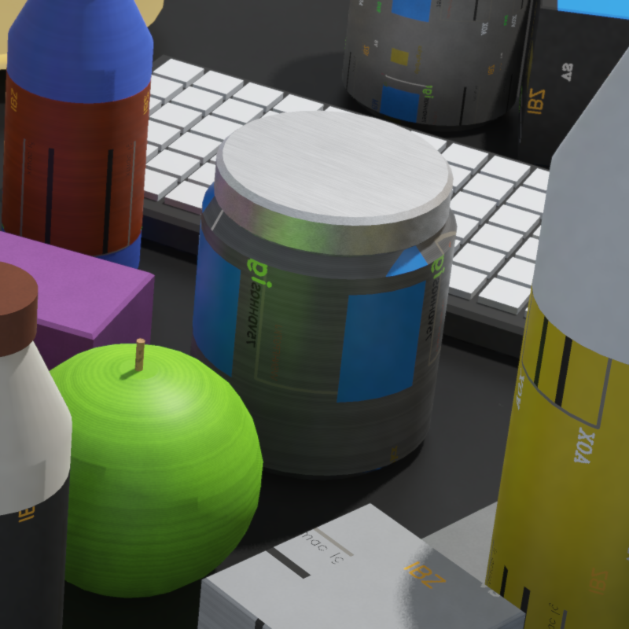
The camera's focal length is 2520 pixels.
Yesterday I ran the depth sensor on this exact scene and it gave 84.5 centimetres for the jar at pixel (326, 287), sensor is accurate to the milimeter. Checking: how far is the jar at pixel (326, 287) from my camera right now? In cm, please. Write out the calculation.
Depth = 84.5 cm (from the question)
No estimate is needed, so the answer is 84.5 cm.
